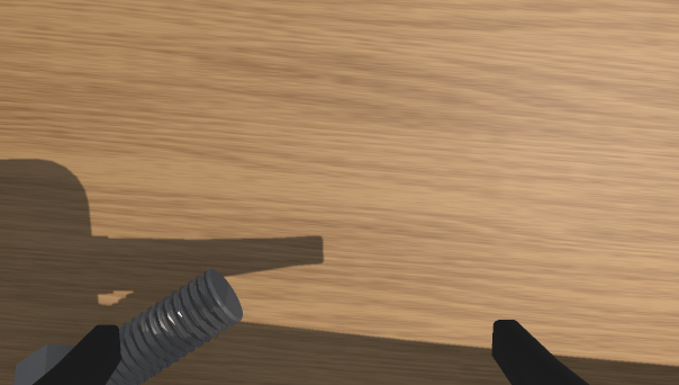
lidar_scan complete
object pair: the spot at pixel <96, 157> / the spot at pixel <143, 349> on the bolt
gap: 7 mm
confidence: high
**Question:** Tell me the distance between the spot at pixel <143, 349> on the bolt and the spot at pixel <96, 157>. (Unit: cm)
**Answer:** It looks closer to 7 cm, so I'd double-check that 7 mm.

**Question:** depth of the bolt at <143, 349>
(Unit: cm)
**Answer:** About 19 cm

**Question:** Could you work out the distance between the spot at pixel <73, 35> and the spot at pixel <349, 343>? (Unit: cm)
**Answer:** About 14 cm

